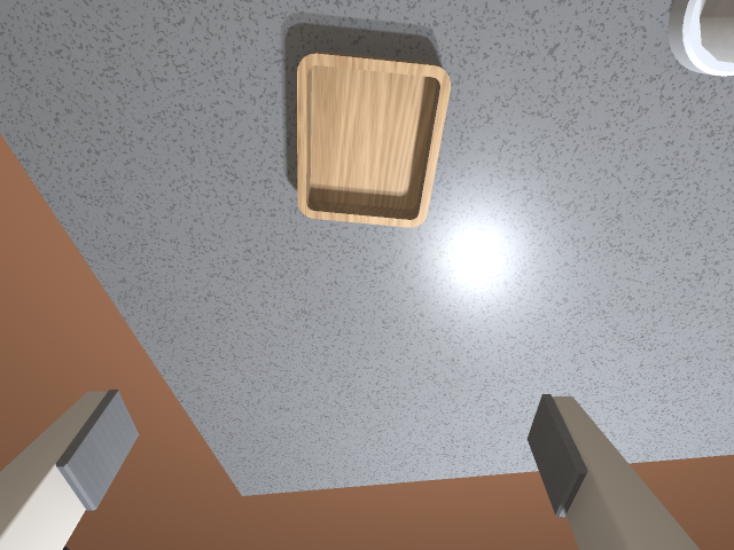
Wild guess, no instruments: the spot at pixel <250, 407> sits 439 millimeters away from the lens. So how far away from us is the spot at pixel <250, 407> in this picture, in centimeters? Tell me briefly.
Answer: Estimated at 54.1 centimeters.
